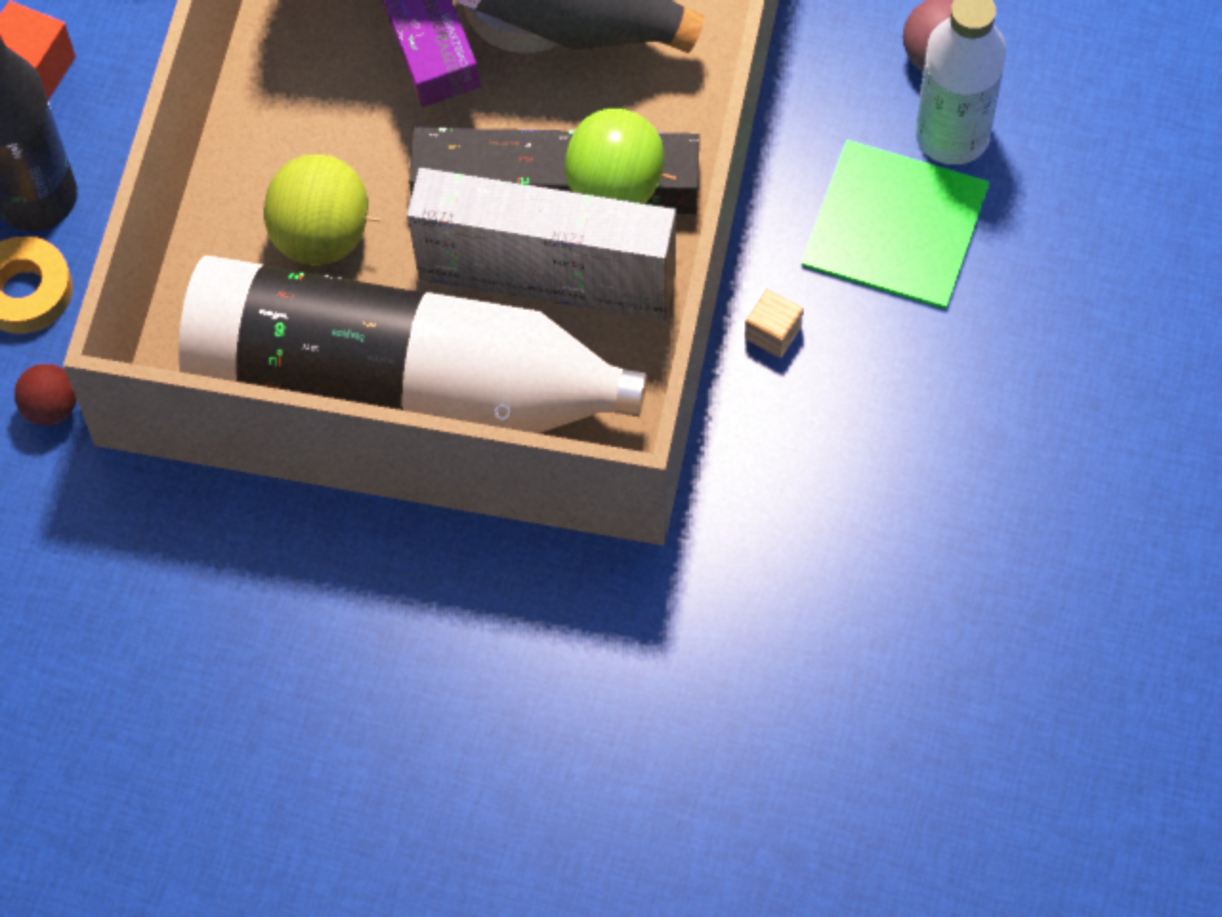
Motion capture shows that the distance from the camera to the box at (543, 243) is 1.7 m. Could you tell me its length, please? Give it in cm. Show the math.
Depth ≈ 170.0 cm, as given
Endpoints: (410, 222), (675, 266)
Size in the image = sqrt((675 - 410)^2 + (266 - 222)^2) = 269 px
Focal length ≈ 2930 px
Real size = depth * size in the image / focal length = 170.0 * 269 / 2930 = 15.6 cm
